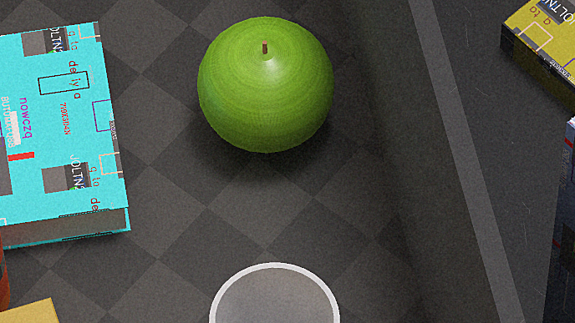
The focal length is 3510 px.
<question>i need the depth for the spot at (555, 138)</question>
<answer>~1.9 m.</answer>
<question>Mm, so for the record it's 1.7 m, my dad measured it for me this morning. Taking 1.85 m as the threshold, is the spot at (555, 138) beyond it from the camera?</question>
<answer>No.</answer>
